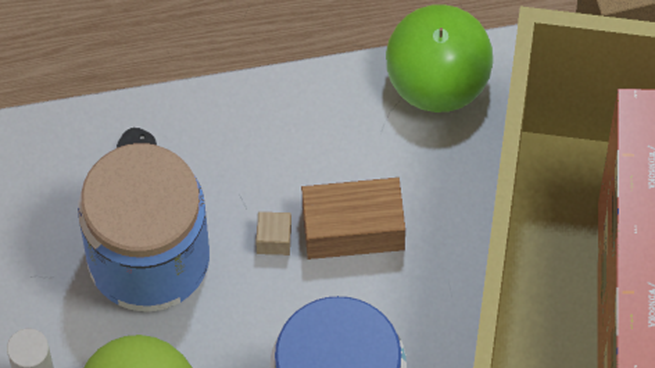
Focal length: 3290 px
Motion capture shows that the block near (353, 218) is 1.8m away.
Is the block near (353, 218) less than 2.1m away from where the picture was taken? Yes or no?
Yes.

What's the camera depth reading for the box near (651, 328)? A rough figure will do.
That's 1.6m.

